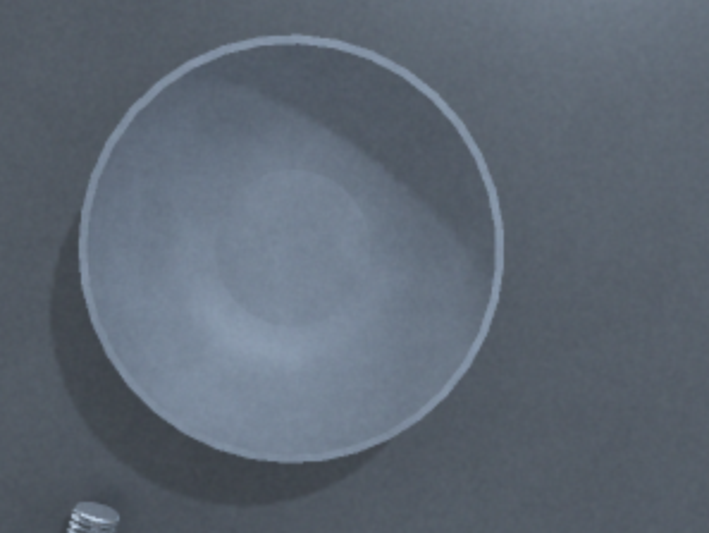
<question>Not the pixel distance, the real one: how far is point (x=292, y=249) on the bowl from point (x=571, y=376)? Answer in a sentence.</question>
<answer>The straight-line distance between point (x=292, y=249) on the bowl and point (x=571, y=376) is 13.3 cm.</answer>
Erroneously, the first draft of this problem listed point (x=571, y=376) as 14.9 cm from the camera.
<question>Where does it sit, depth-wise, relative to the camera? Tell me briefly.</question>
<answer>The depth of point (x=571, y=376) is 45.5 cm.</answer>
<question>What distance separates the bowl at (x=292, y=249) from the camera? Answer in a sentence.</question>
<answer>The distance between the lens and the bowl at (x=292, y=249) is 44.1 cm.</answer>
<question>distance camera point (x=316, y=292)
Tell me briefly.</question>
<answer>Measured from the camera, point (x=316, y=292) is 44.2 cm away.</answer>
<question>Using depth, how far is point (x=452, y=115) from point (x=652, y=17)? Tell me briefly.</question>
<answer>The distance from point (x=452, y=115) to point (x=652, y=17) is 11 cm.</answer>
